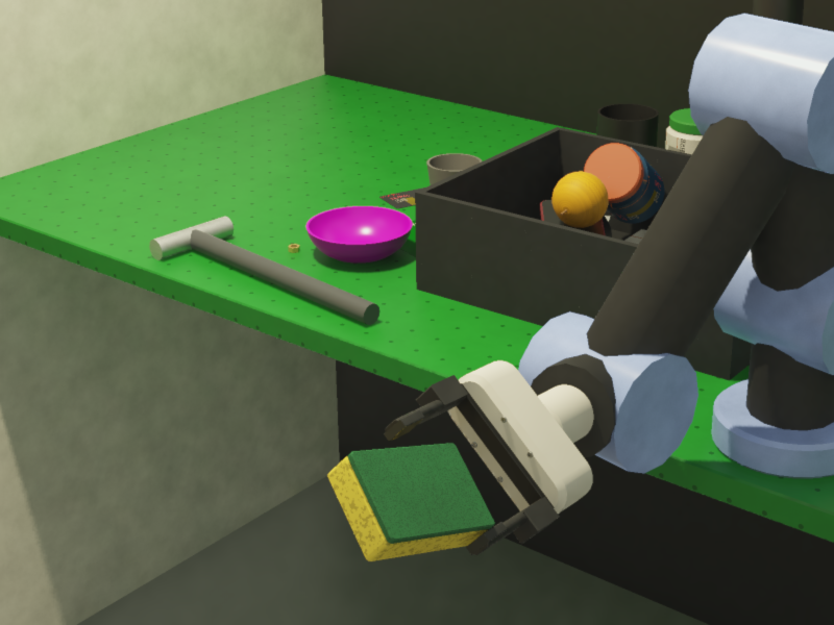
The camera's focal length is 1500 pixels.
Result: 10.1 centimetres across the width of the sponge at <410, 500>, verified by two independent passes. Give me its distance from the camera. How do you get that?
True span ≈ 10.1 cm, as given
Endpoints: (402, 447), (419, 552)
Apparent span = √((419 - 402)² + (552 - 447)²) = 106 px
Depth = focal length · true span / apparent span = 1500 · 10.1 / 106 = 142.9 cm
